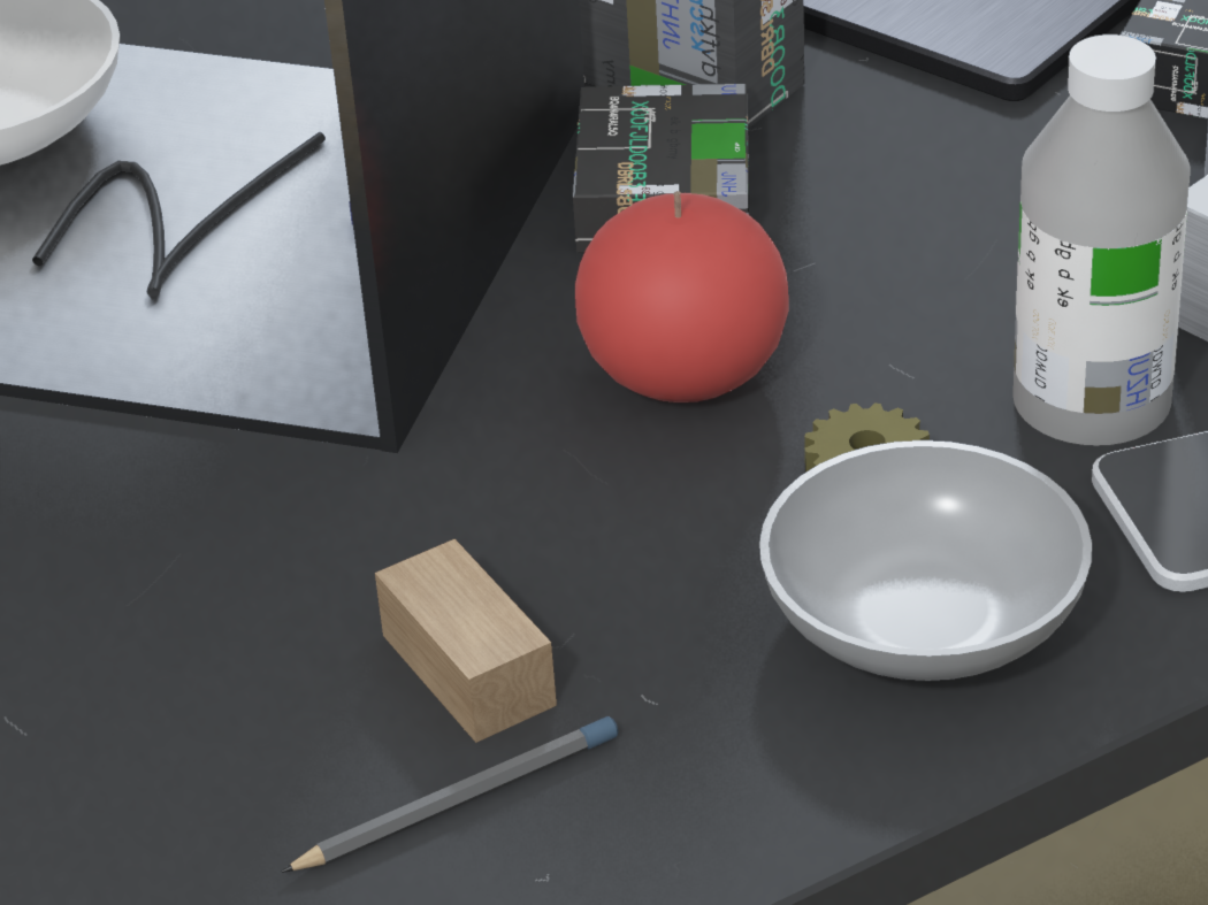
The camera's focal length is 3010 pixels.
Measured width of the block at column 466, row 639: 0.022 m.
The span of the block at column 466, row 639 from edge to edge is 0.022 m.
